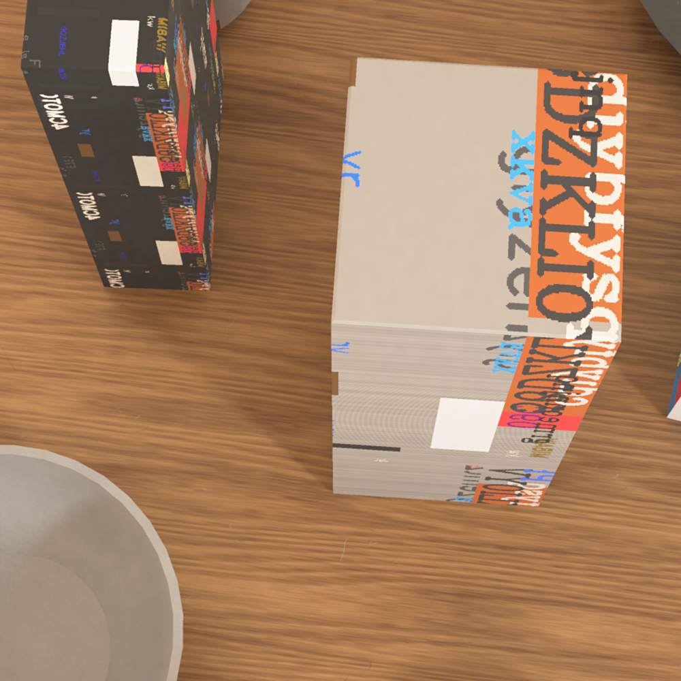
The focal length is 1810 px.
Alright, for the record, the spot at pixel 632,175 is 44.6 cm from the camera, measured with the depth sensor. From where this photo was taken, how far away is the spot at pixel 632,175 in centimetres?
44.6
